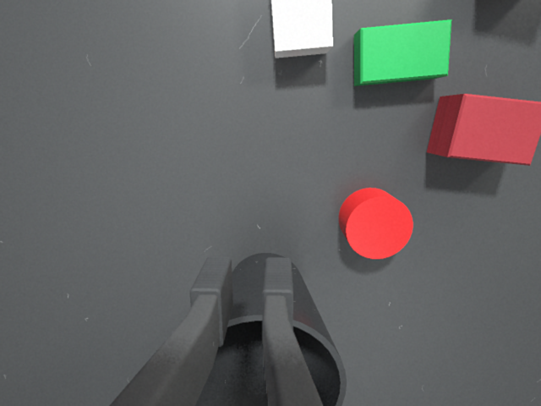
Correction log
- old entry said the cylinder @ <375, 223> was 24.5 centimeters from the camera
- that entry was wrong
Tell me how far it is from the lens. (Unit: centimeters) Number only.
19.8

